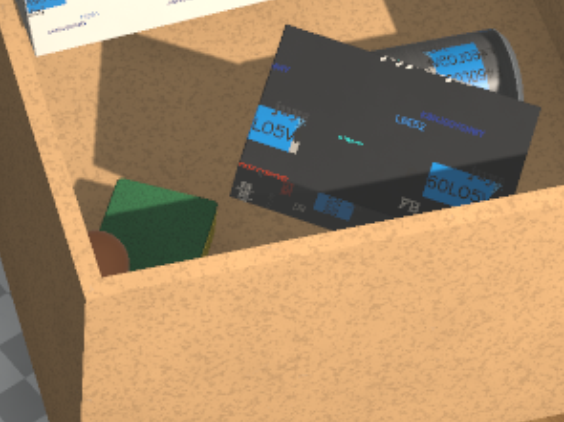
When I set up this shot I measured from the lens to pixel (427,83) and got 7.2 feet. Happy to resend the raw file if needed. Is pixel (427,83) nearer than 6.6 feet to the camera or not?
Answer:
no
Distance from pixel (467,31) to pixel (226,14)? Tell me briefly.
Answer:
I get 0.7 feet.
